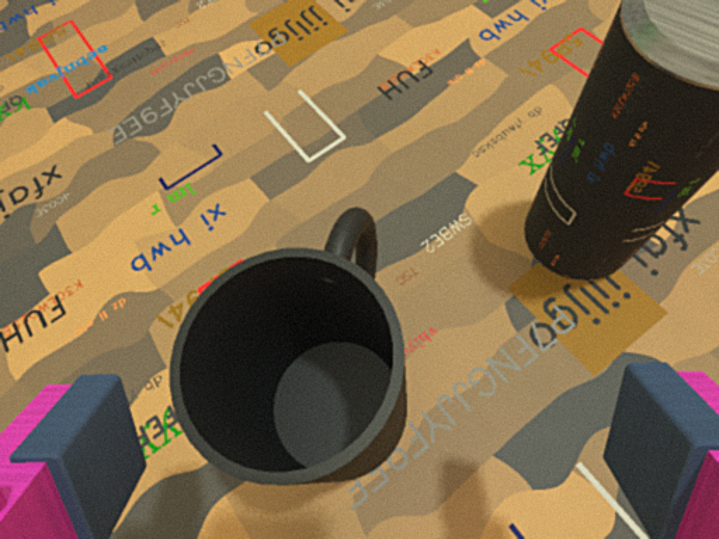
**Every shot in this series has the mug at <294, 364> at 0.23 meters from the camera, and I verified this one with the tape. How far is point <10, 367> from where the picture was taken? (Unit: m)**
0.249 meters

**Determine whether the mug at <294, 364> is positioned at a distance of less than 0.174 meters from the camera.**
no

